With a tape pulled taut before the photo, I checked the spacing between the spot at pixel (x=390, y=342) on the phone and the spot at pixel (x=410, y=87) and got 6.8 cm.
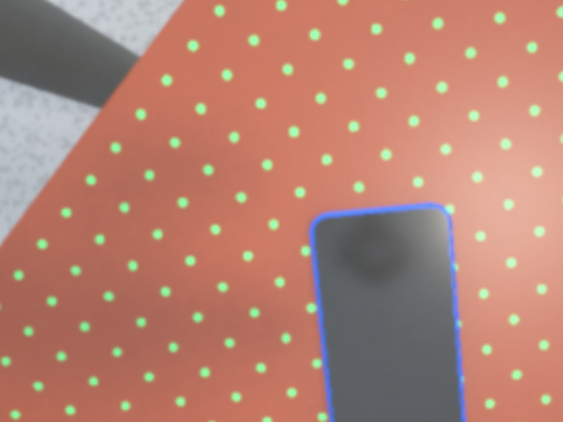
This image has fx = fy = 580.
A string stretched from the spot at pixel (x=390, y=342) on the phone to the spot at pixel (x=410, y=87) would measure 6.8 cm.
